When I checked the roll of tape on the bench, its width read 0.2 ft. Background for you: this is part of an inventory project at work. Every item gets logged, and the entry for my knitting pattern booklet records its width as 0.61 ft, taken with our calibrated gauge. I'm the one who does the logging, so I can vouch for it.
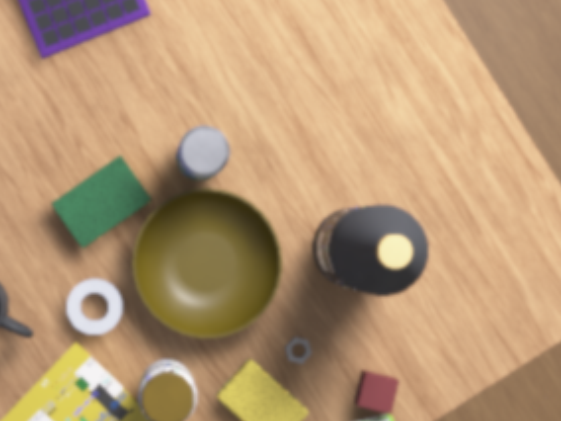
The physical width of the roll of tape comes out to 0.2 ft.
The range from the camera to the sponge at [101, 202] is 5.9 ft.
